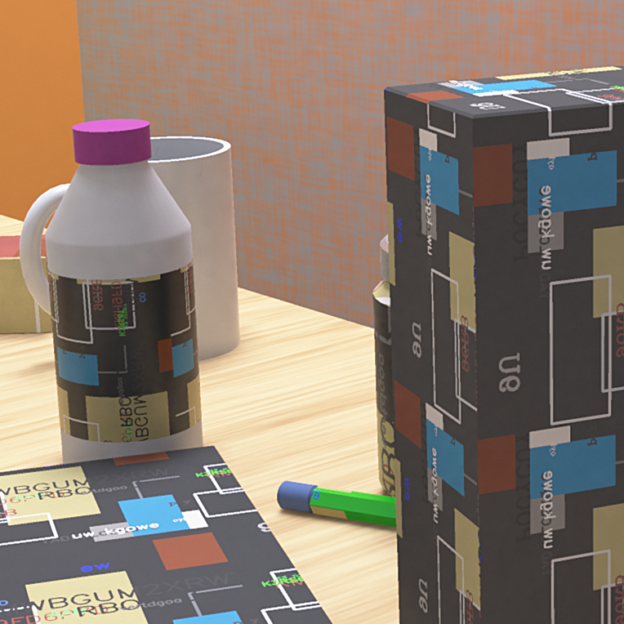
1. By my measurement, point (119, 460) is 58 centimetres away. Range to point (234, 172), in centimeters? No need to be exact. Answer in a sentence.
The depth is 112 centimetres.
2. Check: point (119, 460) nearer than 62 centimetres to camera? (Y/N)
Y
